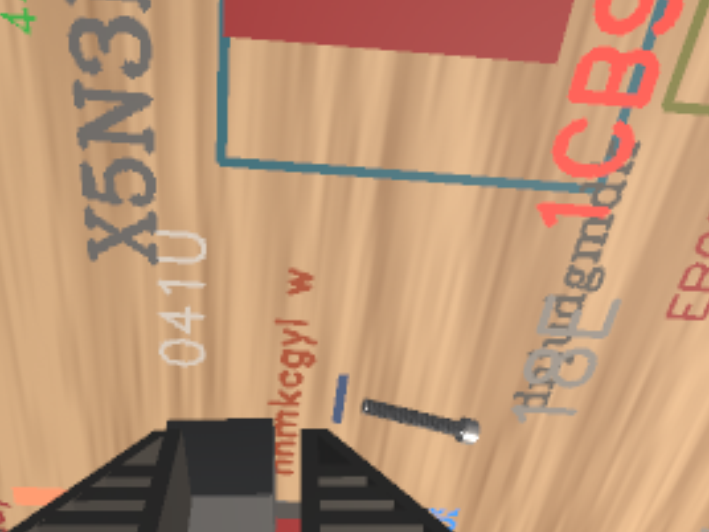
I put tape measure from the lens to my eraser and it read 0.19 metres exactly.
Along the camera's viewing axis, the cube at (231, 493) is 0.153 metres out.
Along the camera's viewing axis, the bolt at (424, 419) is 0.174 metres out.
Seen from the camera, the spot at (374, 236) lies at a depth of 0.154 metres.
